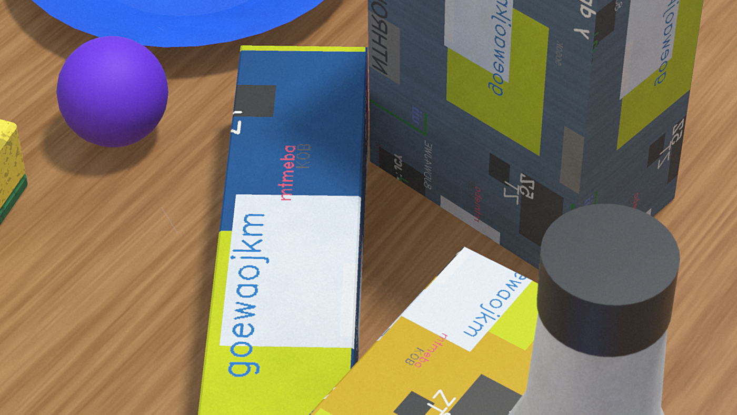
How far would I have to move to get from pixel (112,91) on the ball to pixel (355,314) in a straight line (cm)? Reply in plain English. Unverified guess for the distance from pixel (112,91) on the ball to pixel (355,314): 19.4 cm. About 15 cm, straight-line.
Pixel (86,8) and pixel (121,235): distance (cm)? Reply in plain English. It's about 12.5 cm.
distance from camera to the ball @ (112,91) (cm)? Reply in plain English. The camera is 74.4 cm from the ball @ (112,91).
